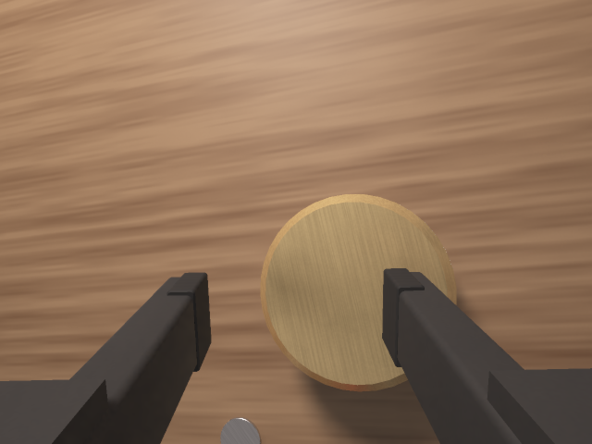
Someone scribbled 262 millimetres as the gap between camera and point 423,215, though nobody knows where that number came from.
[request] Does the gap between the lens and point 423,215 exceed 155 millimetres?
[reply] Yes
